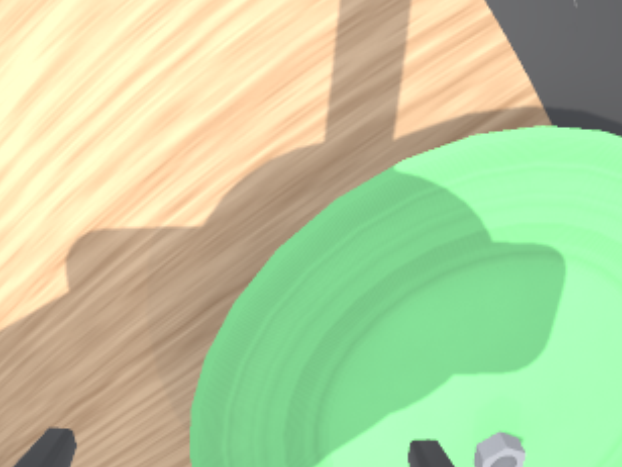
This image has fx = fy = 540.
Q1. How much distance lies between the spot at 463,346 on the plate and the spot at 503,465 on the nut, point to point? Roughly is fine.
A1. 0.07 meters.

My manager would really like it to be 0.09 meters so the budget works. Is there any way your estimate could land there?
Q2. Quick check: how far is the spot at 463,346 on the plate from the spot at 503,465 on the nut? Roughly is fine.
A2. 0.07 meters.

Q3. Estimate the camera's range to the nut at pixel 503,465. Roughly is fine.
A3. 0.21 meters.

